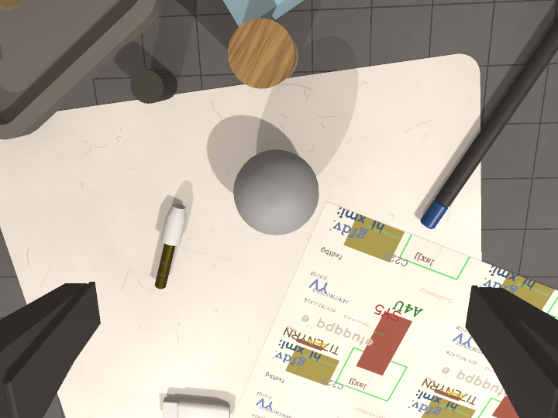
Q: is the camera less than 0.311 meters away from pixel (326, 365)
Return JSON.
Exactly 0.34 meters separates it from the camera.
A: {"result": false}
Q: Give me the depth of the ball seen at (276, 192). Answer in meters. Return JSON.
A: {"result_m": 0.248}
